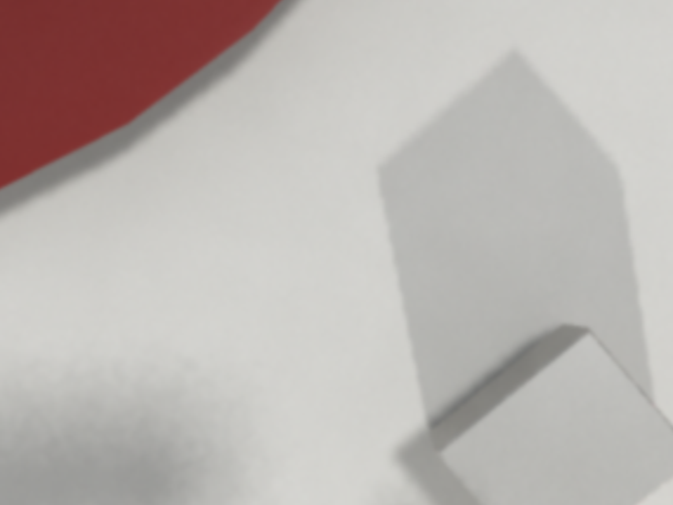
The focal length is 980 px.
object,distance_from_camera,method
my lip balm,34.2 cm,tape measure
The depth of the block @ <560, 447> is 13.7 cm.
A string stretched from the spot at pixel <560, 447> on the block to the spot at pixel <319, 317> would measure 4.4 cm.
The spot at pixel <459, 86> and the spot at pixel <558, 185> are 2.2 cm apart.
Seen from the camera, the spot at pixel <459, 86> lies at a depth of 16 cm.
